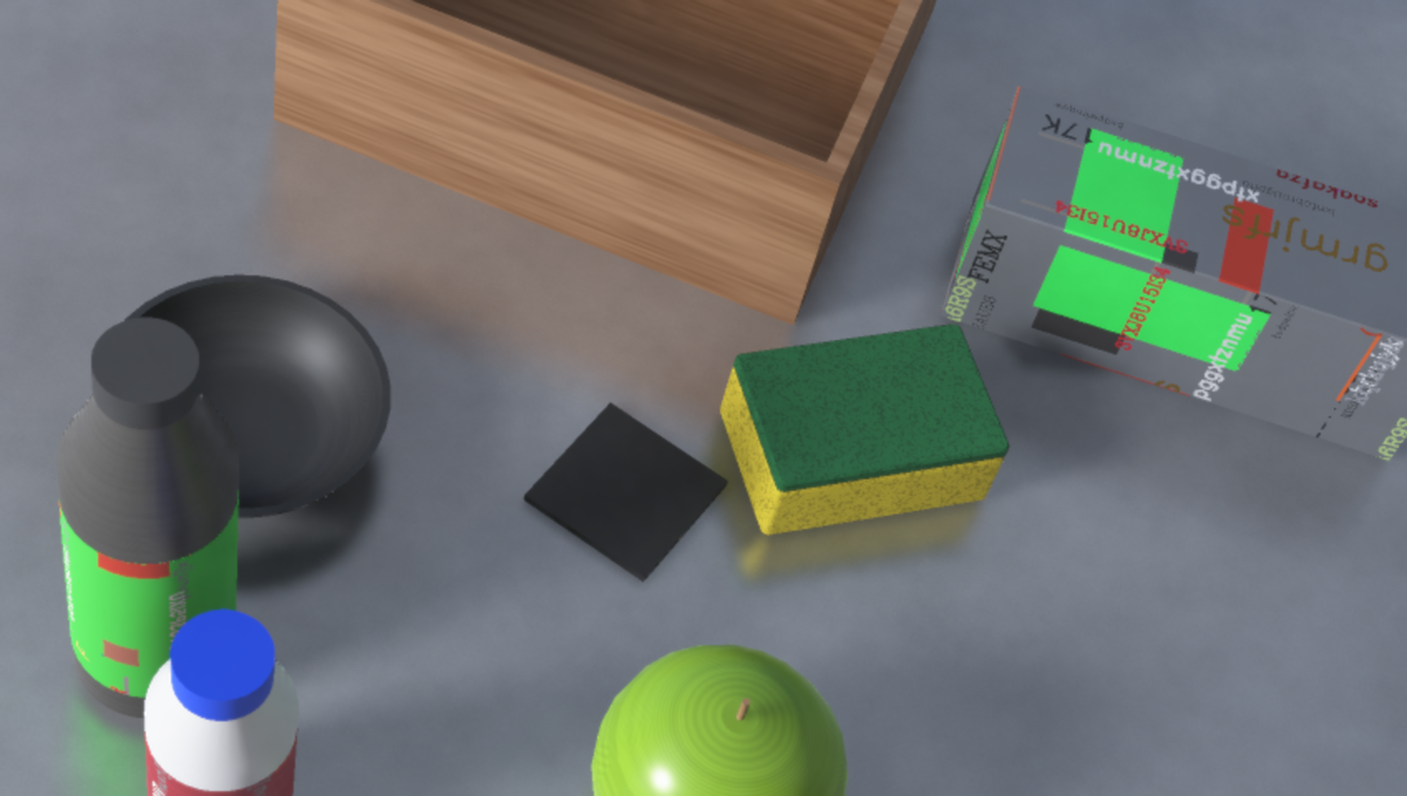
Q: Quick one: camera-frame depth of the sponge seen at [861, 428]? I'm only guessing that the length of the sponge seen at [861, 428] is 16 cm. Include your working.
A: Physical span ~ 9.6 cm
Edges: (733, 447), (992, 405)
Span in the image = sqrt((992 - 733)**2 + (447 - 405)**2) = 262 px
Focal length ~ 2480 px
Depth = focal length * physical span / span in the image = 2480 * 9.6 / 262 = 90.9 cm
